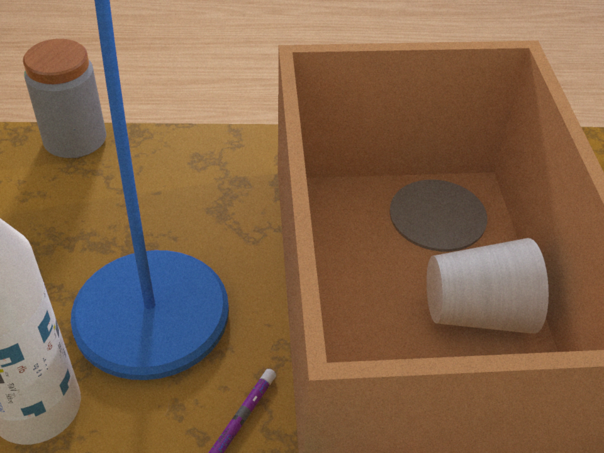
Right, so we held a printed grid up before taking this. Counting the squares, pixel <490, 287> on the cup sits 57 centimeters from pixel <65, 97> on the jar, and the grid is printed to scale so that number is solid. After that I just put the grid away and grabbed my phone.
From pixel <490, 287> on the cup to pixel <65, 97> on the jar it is 57 centimeters.
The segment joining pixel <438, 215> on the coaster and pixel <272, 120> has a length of 133 centimeters.
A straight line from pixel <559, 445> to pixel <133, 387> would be 42.7 centimeters long.
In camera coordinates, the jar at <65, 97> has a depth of 97.7 centimeters.
